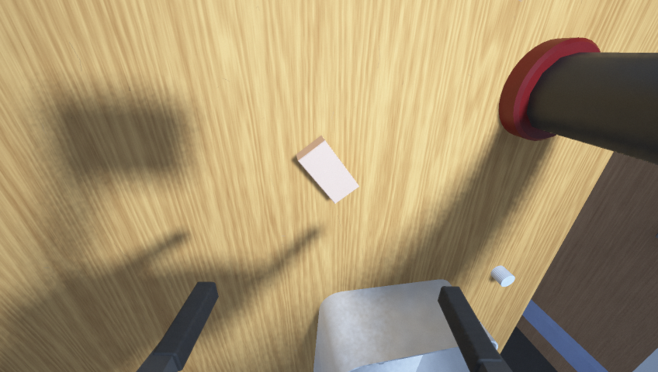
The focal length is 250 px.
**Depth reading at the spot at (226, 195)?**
About 9 inches.

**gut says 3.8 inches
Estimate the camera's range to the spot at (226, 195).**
I'd say 9 inches.

